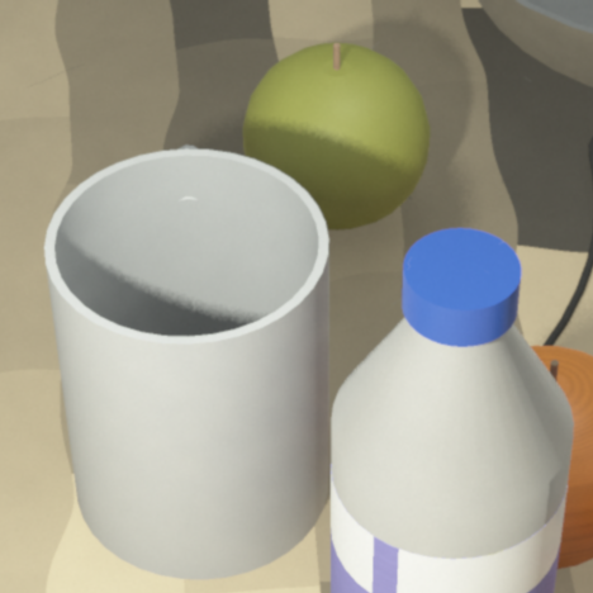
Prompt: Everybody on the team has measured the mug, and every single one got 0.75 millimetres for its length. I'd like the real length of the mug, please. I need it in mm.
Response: I think there's been a mix-up: it looks like 140 millimetres, not 0.75 millimetres.

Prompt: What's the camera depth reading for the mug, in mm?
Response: 678 millimetres

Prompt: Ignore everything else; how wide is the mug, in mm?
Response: 83 millimetres

